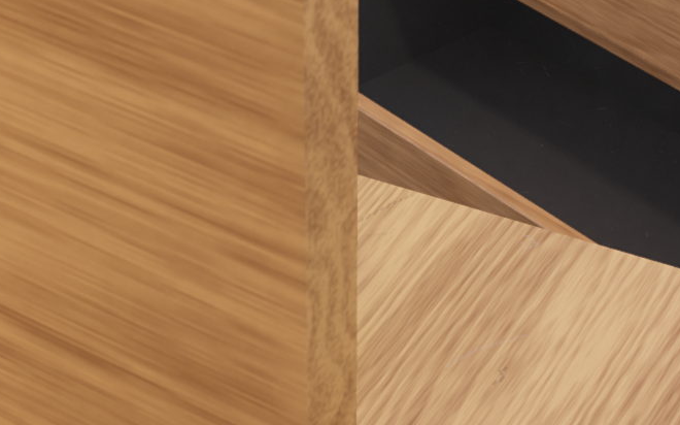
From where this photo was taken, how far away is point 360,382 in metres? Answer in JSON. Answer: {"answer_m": 0.531}
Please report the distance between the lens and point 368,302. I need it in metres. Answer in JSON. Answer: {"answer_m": 0.554}
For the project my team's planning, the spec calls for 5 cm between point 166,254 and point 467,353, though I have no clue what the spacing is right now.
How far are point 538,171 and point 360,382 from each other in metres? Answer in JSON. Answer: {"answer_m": 1.063}
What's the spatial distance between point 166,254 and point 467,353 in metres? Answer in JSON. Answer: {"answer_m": 0.163}
